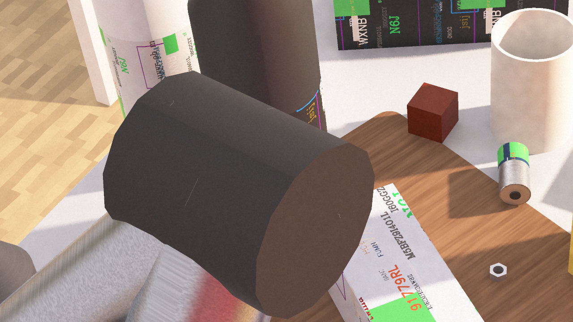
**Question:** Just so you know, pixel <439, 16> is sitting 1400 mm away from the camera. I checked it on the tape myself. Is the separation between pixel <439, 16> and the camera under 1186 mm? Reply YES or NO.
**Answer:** NO

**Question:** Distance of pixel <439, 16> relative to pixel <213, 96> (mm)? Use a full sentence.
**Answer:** The distance from pixel <213, 96> to pixel <439, 16> is 672 mm.

